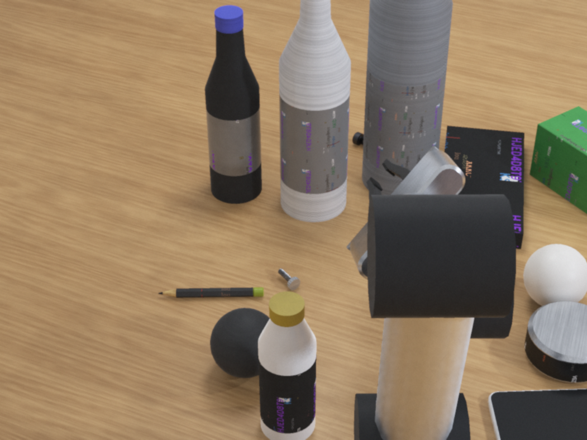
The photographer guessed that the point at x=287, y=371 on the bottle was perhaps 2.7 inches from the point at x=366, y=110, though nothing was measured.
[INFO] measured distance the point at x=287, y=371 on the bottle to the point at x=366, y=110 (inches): 16
